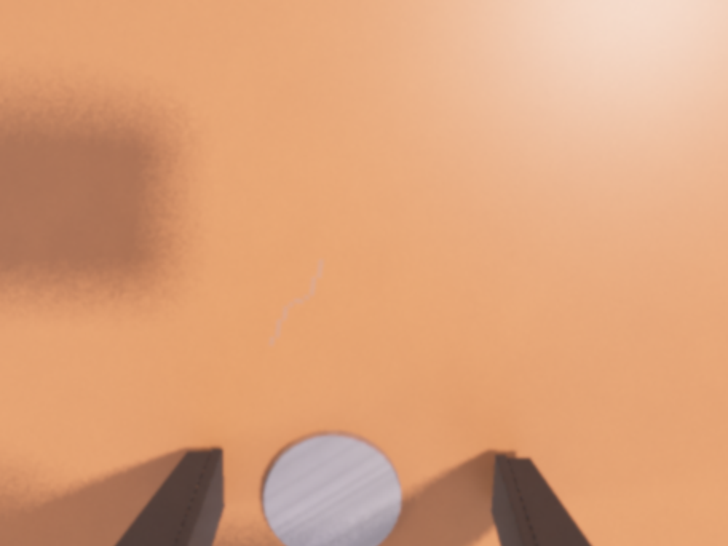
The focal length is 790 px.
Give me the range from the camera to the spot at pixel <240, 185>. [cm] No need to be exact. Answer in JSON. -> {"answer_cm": 10}
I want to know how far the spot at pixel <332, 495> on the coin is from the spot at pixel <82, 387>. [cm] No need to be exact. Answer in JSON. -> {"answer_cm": 4}
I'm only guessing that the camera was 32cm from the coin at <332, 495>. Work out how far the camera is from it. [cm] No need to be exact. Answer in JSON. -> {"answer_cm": 11}
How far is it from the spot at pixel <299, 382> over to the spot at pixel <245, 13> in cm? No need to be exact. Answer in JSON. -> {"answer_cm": 5}
